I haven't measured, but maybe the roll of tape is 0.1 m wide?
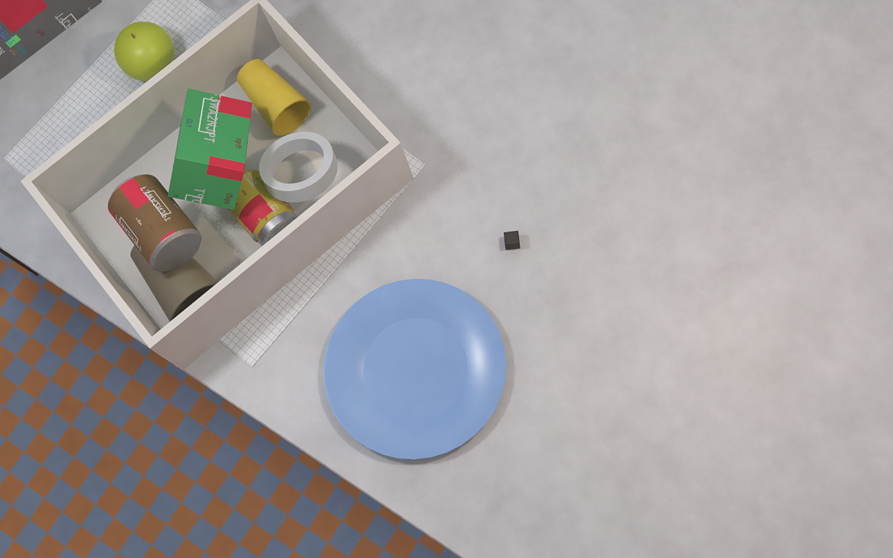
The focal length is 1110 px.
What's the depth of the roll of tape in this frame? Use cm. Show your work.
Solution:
Physical size ≈ 9.9 cm
Edges: (264, 184), (332, 150)
Size in the image = √((332 - 264)² + (184 - 150)²) = 76 px
Distance from the camera = focal length × physical size / size in the image = 1110 × 9.9 / 76 = 144.6 cm
